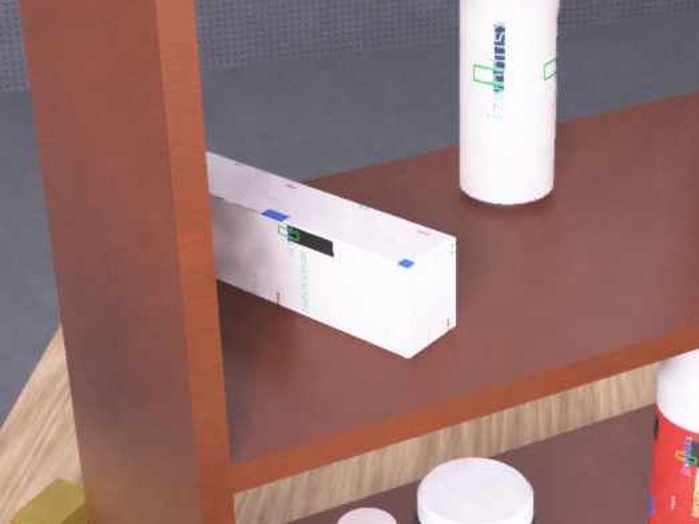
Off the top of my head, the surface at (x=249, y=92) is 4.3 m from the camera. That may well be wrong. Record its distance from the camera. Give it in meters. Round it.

3.6 m

